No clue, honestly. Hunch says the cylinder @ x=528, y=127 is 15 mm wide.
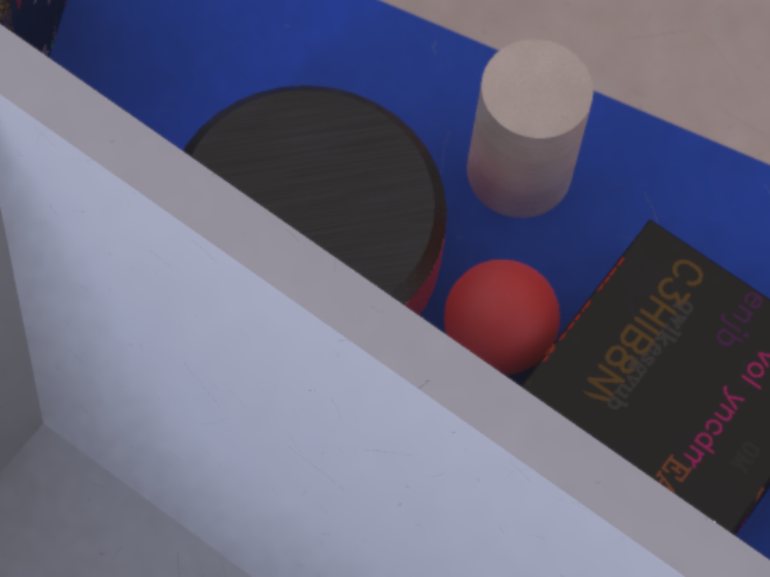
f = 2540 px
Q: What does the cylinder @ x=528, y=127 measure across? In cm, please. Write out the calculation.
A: Depth ~ 76.7 cm
Edge pixels: (476, 119), (582, 138)
Apparent span = sqrt((582 - 476)**2 + (138 - 119)**2) = 108 px
Actual span = depth * apparent span / focal length = 76.7 * 108 / 2540 = 3.3 cm
